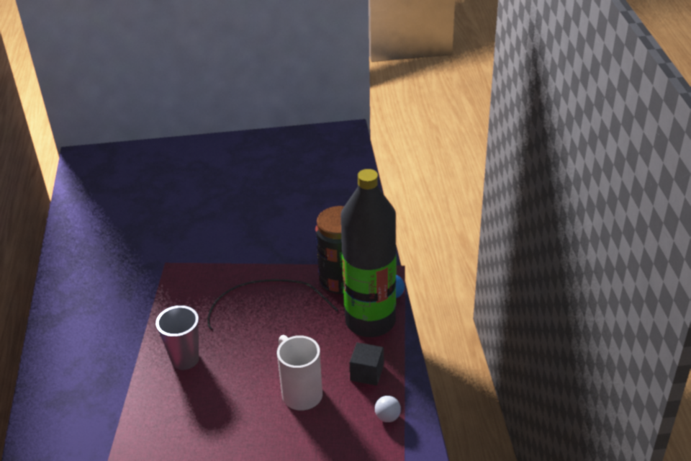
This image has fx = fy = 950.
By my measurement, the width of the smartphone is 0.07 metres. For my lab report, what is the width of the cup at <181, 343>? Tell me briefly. Maybe 0.06 metres.
